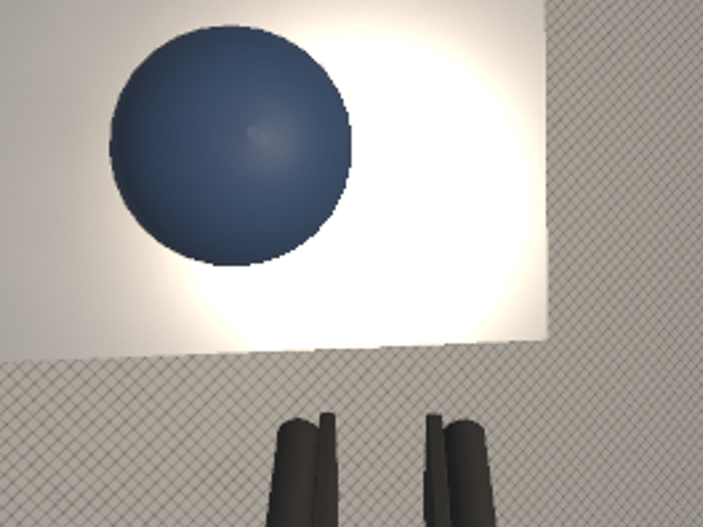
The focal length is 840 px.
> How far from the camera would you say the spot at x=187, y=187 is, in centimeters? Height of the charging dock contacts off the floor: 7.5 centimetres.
About 20.4cm
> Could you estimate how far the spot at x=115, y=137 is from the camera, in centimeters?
About 21.5cm
